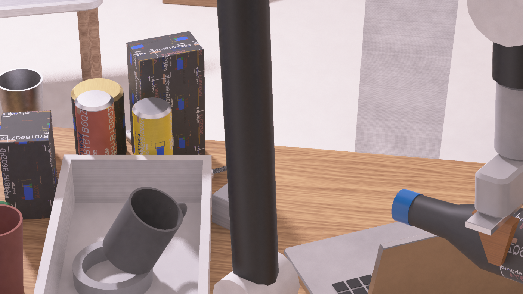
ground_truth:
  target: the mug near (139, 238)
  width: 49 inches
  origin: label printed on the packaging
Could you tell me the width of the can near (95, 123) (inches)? 2 inches
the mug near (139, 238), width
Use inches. About 2.7 inches, going by the photo. Is 49 inches a typo?
